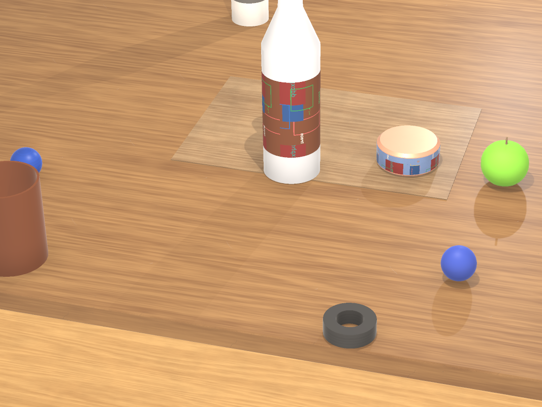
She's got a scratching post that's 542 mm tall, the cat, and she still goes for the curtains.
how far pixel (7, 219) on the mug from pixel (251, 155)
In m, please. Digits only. 0.4
